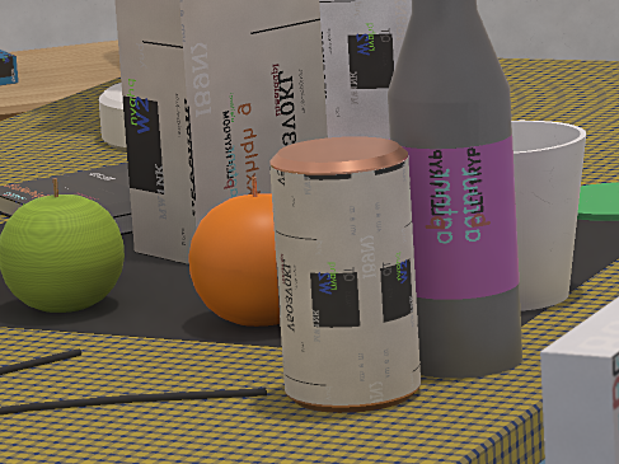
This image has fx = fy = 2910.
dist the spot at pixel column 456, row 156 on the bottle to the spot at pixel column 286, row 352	0.12 metres
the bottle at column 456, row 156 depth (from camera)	1.41 metres
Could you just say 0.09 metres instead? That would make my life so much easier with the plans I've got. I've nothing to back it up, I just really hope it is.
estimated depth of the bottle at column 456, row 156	1.41 metres
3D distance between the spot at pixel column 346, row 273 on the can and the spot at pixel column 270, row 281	0.15 metres
